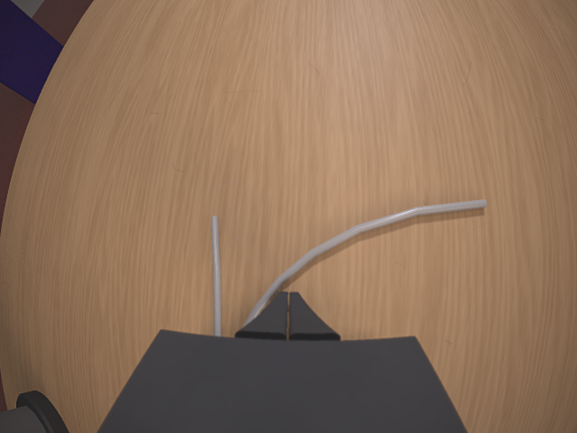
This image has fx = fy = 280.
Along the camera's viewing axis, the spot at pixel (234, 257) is 15.7 centimeters out.
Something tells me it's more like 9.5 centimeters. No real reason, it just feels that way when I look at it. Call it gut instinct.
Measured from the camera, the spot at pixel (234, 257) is 15.7 centimeters away.
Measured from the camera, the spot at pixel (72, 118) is 22 centimeters away.
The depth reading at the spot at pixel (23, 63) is 118.2 centimeters.
